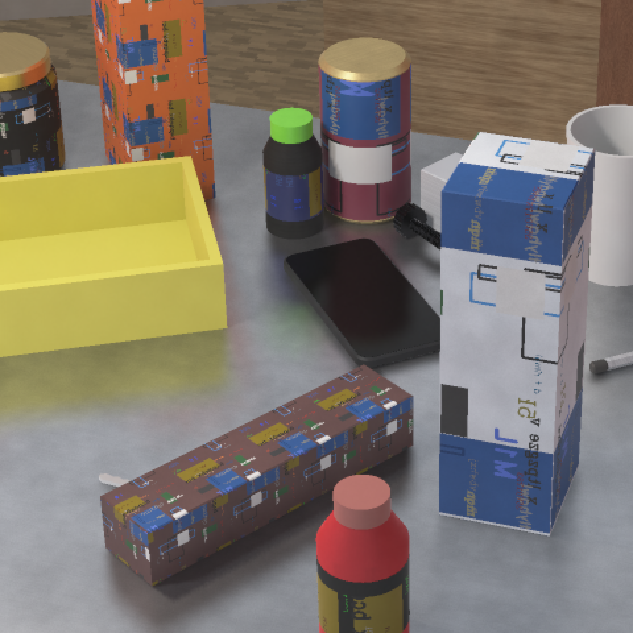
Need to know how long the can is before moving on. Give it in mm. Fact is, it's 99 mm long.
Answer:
99
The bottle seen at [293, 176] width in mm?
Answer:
31
